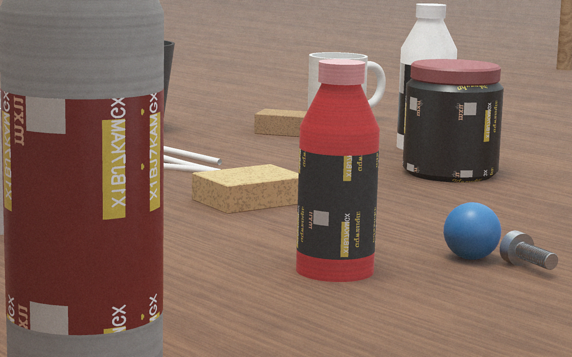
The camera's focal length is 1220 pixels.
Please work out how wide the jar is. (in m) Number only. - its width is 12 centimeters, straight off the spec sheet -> 0.12
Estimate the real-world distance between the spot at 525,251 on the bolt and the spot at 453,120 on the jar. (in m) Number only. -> 0.385
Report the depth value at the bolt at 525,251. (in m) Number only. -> 1.149
